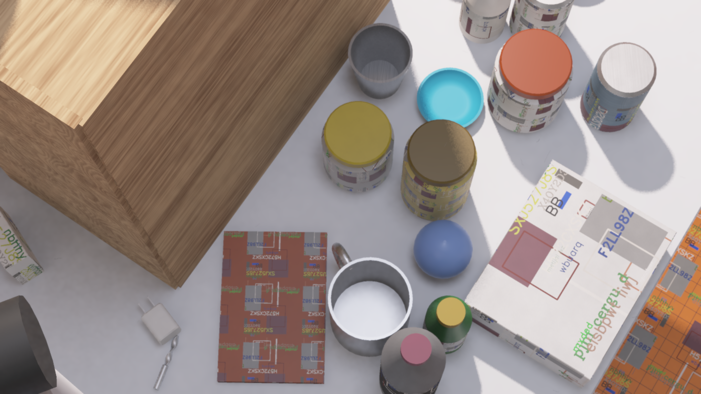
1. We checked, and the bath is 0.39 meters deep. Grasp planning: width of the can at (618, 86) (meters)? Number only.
0.06
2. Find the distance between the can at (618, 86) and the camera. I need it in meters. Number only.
1.4
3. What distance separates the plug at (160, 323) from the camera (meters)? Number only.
1.42
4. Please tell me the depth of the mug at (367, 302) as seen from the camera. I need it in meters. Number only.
1.45
